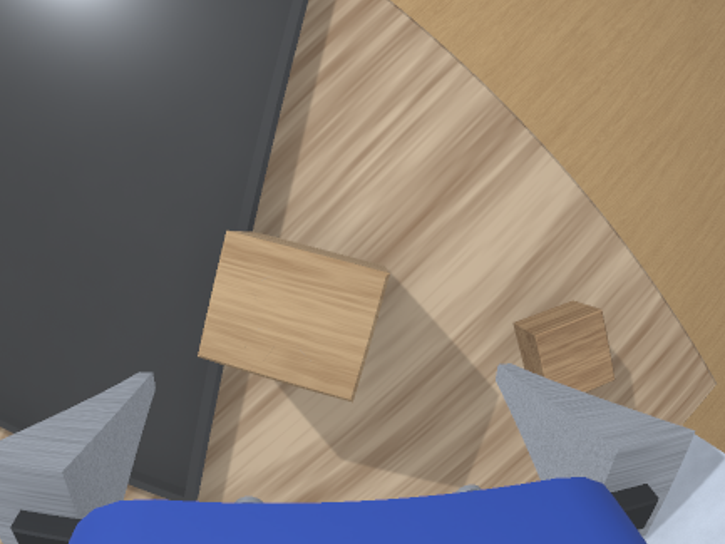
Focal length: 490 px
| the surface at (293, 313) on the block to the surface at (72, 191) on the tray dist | 14.8cm. |
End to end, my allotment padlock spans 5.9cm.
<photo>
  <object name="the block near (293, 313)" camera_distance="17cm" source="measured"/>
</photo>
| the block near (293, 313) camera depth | 17cm. |
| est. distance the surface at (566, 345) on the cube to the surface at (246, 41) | 20cm. |
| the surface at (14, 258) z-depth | 21.9cm. |
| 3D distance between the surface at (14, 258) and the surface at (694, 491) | 51.2cm. |
